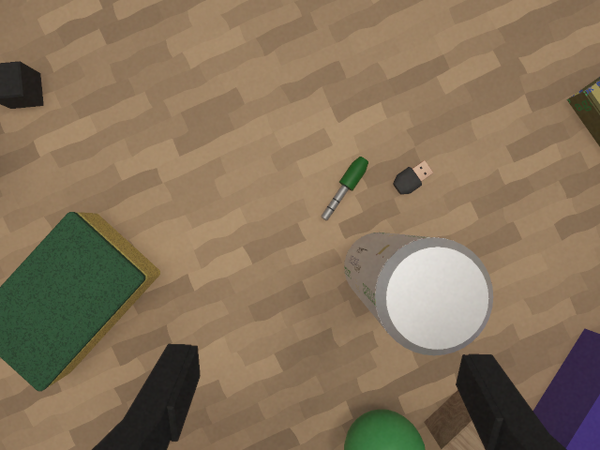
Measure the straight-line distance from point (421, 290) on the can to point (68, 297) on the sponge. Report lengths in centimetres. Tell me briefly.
Straight line: 23.3 cm.

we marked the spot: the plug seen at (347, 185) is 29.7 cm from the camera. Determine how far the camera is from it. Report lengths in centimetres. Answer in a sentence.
That's 29.7 cm.

